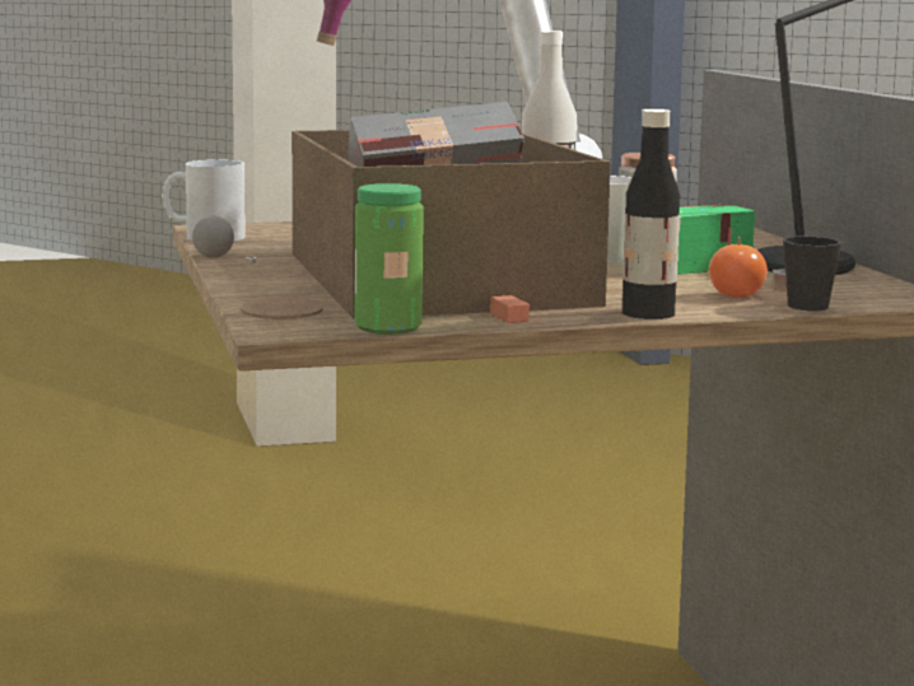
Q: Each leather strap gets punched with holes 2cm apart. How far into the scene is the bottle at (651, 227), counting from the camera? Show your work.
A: Actual size: about 23.2 cm
Edges: (648, 319), (656, 110)
Apparent size = sqrt((656 - 648)^2 + (319 - 110)^2) = 209 px
Focal length: about 1500 px
Distance from the camera = focal length * actual size / apparent size = 1500 * 23.2 / 209 = 166.5 cm
